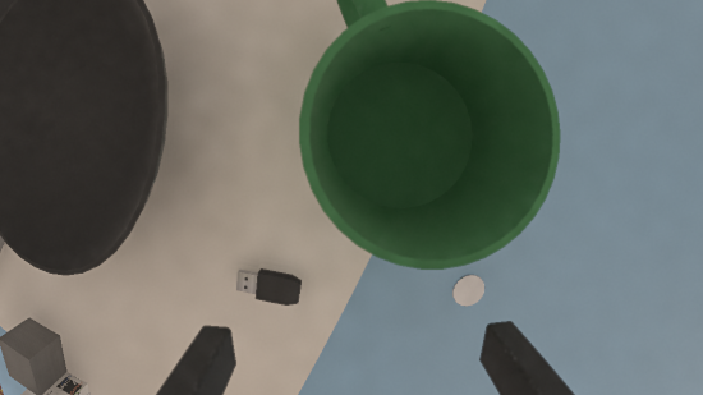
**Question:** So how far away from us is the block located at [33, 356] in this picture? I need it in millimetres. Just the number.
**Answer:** 169

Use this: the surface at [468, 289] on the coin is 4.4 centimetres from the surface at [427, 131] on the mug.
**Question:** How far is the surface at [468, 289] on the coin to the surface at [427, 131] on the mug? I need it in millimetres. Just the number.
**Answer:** 44

